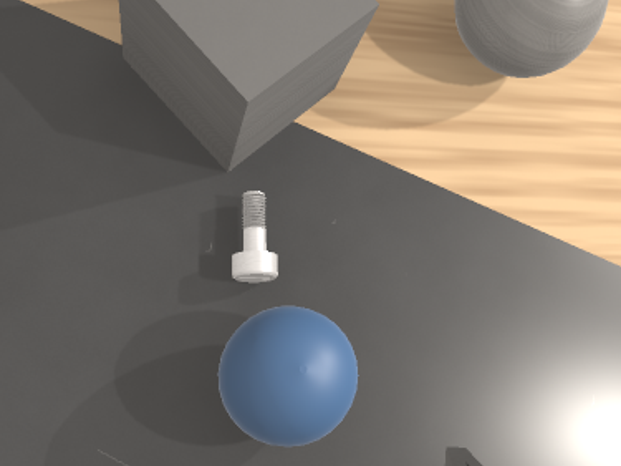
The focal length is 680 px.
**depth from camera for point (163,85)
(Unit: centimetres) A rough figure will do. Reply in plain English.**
Roughly 24 cm.

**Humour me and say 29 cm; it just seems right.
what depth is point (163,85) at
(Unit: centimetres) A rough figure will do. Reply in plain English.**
About 24 cm.

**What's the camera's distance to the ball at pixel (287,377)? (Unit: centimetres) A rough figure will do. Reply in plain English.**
I'd estimate 19 cm.

